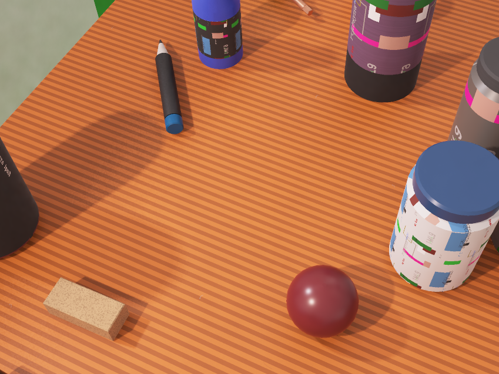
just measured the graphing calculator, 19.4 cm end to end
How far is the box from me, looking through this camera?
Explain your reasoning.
Real size ≈ 6.5 cm
Opposite edges: (50, 292), (123, 324)
Size in the image = √((123 - 50)² + (324 - 292)²) = 80 px
Focal length ≈ 660 px
Depth = focal length · real size / size in the image = 660 · 6.5 / 80 = 53.6 cm
